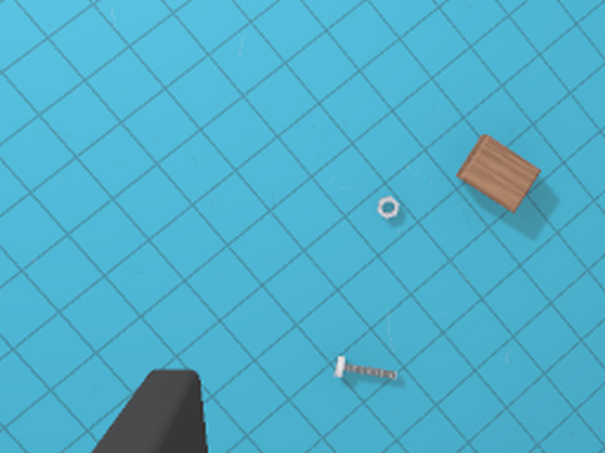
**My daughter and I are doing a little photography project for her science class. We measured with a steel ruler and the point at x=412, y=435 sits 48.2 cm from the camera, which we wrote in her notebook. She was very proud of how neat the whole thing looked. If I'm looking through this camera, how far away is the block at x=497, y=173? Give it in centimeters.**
43.4 cm

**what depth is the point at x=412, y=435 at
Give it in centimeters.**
48.2 cm

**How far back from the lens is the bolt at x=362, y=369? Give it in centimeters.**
47 cm

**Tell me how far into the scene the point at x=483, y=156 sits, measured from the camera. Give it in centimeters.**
43.3 cm

